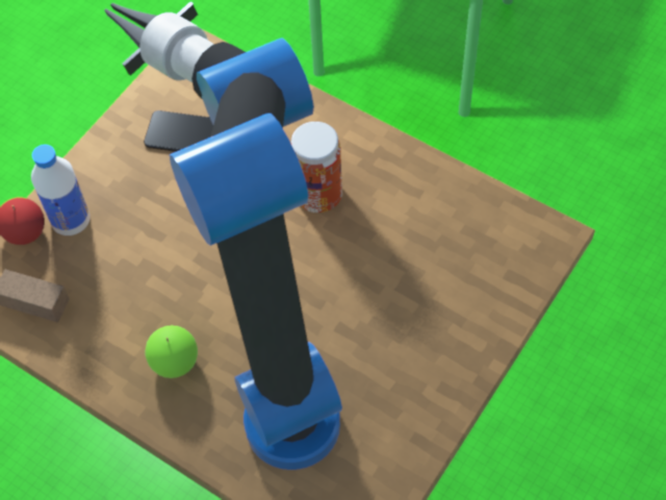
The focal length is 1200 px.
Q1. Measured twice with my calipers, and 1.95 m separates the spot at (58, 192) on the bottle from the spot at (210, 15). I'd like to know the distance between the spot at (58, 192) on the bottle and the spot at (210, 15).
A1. 1.95 m

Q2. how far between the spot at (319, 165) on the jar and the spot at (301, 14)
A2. 1.93 m

